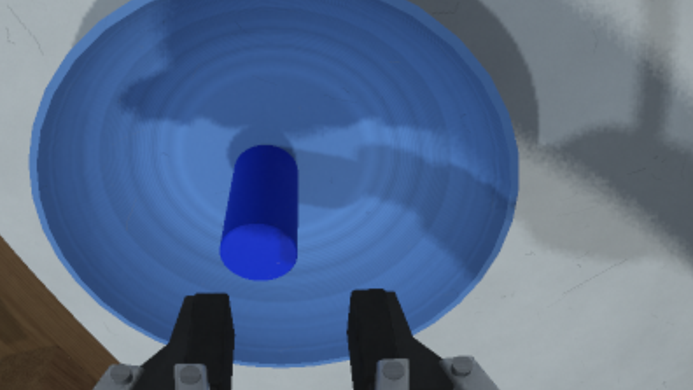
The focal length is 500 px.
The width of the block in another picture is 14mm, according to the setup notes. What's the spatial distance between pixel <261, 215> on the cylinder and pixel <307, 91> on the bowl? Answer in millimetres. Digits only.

51

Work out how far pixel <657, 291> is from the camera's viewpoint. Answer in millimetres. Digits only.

273

